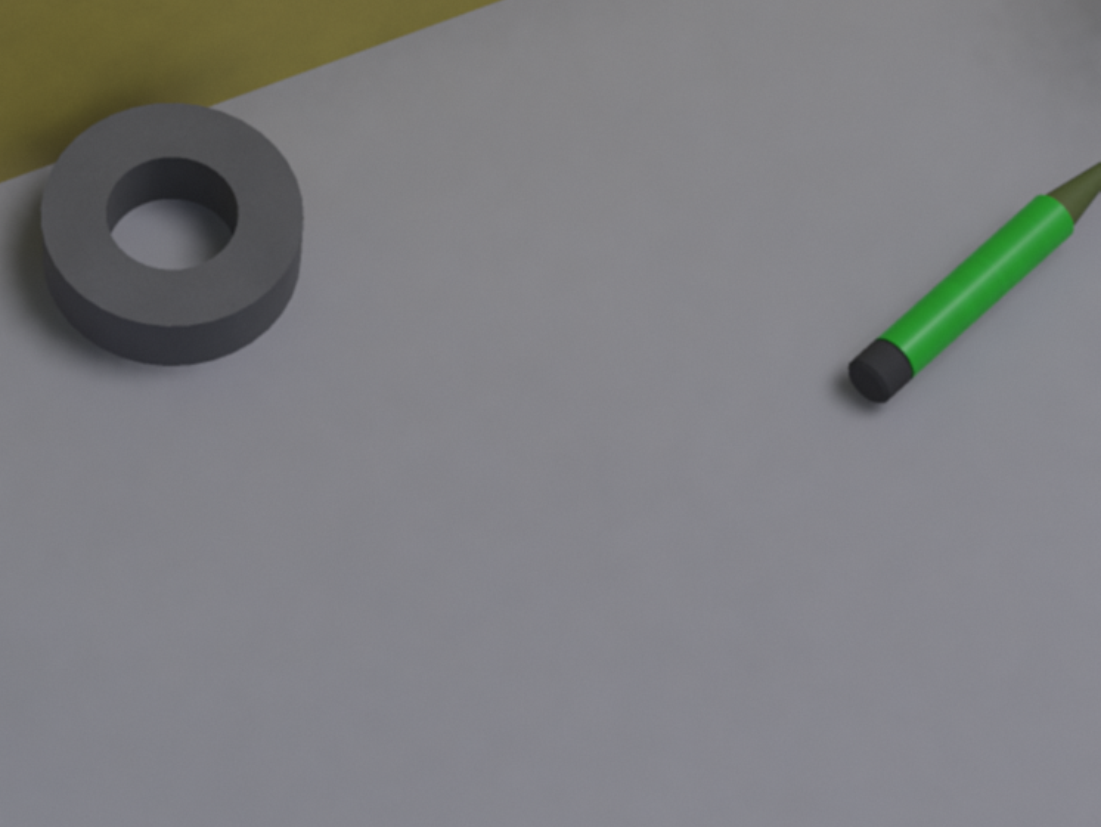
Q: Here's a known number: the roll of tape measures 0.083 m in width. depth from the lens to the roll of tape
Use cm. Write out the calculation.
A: Physical size ≈ 8.3 cm (from the question)
Opposite edges: (42, 234), (301, 234)
Size in the image = 301 − 42 = 259 px
Focal length ≈ 4120 px
Depth = focal length × physical size ÷ size in the image = 4120 × 8.3 ÷ 259 = 132.0 cm
